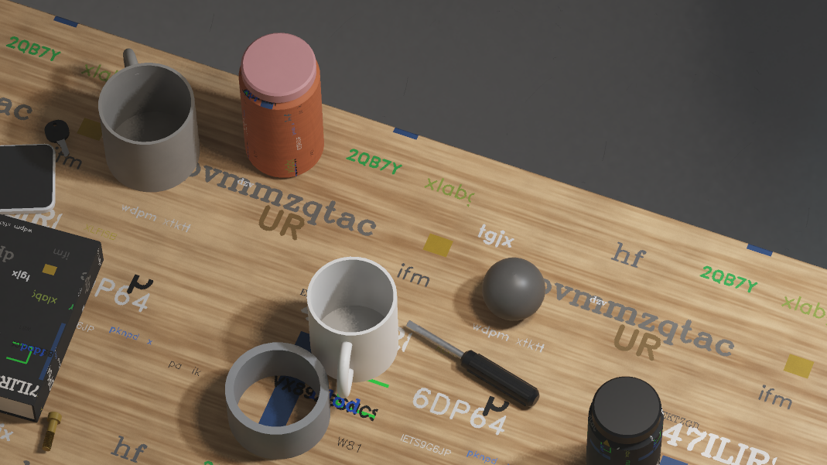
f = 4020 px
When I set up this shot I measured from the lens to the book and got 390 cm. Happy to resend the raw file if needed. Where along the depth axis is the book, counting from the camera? 390 cm.
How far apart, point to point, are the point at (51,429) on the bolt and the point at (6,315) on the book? 12 cm.
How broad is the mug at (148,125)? 9 cm.
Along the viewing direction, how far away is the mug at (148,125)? 404 cm.
